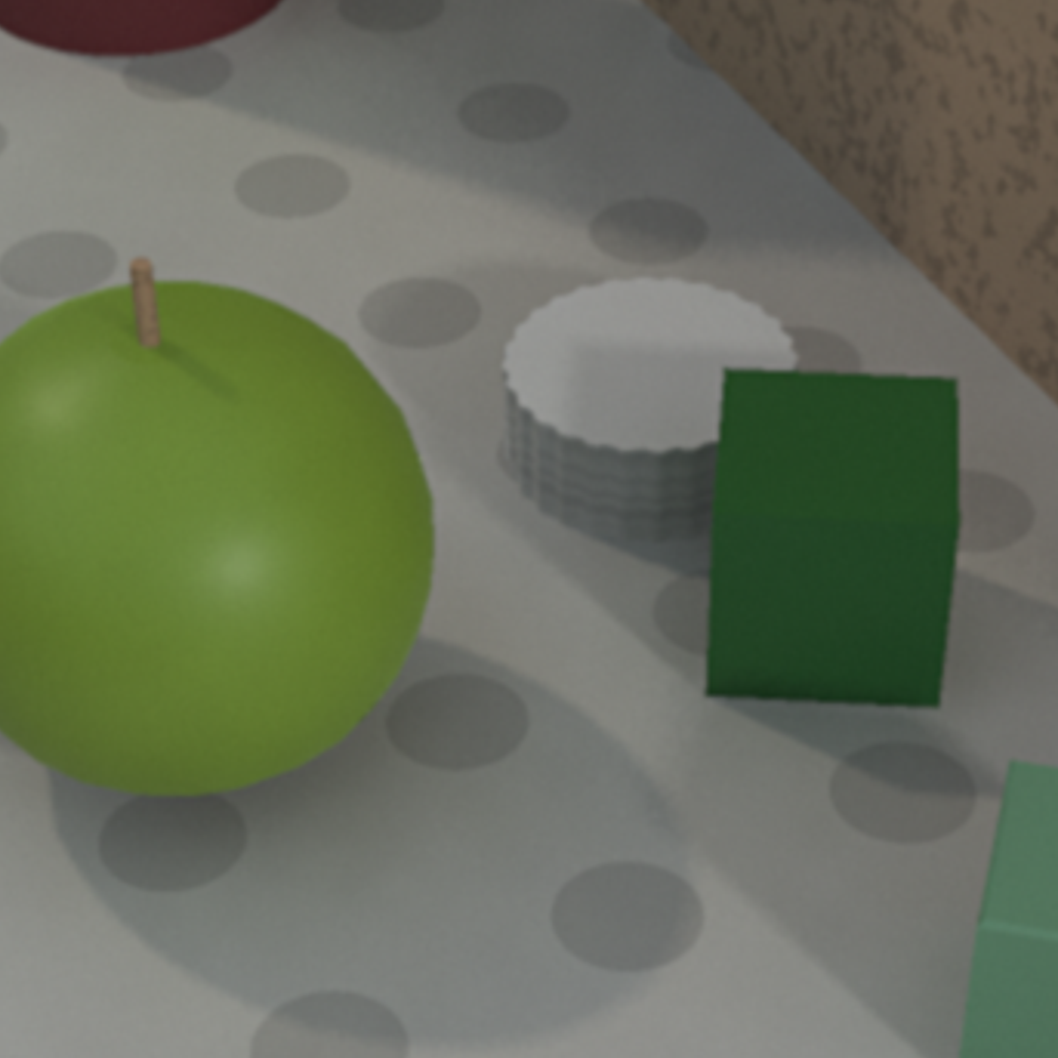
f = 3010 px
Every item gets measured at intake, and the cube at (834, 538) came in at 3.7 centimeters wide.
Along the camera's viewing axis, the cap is 50.9 centimeters out.
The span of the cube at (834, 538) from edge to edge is 3.7 centimeters.
